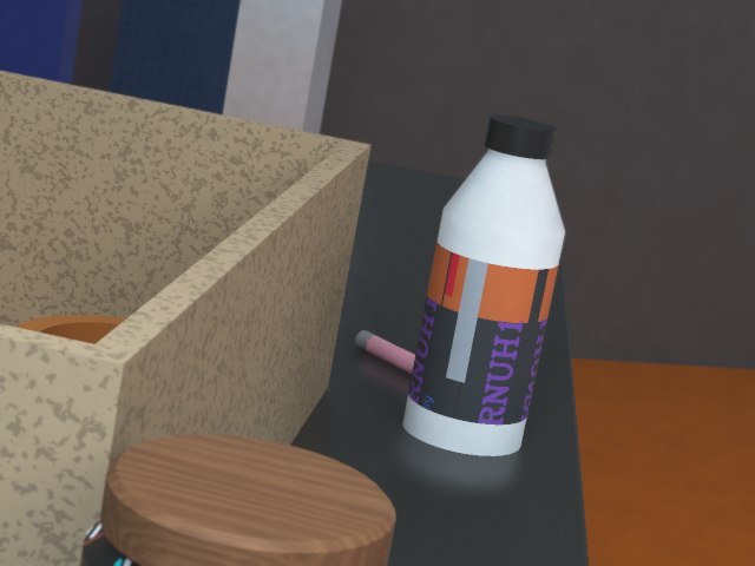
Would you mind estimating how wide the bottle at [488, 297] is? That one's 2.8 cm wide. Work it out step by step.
Physical span ≈ 2.8 cm (from the question)
There's nothing to calculate: the width is 2.8 cm.
